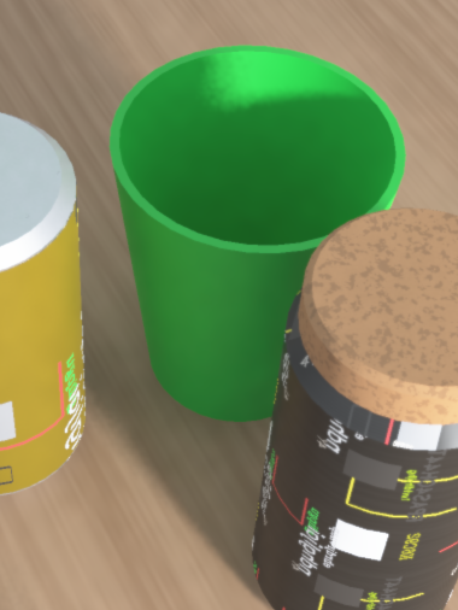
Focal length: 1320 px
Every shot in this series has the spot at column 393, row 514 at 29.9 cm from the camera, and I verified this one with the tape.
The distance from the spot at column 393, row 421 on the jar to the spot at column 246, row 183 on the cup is 14.6 cm.
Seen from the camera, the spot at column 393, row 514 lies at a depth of 29.9 cm.
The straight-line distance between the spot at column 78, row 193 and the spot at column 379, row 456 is 21.1 cm.
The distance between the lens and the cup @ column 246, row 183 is 40.7 cm.
